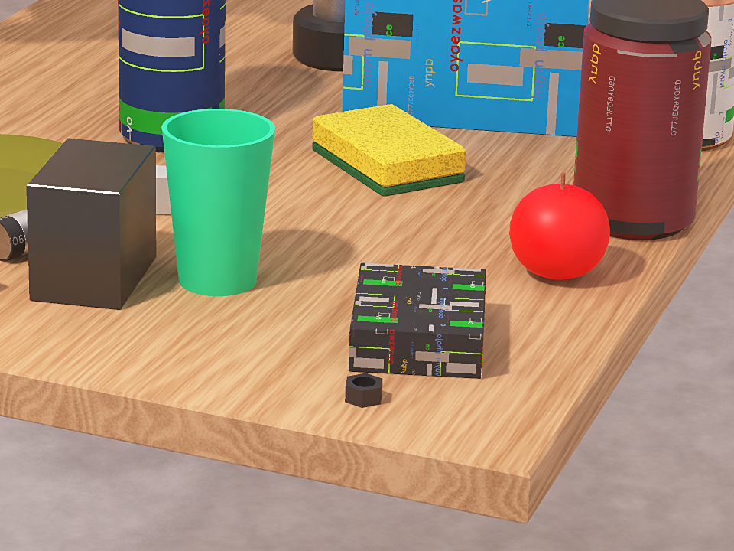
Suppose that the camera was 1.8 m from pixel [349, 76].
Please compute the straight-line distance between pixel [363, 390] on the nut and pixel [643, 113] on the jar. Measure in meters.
About 0.32 m
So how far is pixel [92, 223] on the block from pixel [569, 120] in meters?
About 0.47 m
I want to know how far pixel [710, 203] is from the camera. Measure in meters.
About 1.68 m
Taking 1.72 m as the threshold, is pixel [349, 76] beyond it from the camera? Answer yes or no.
Yes
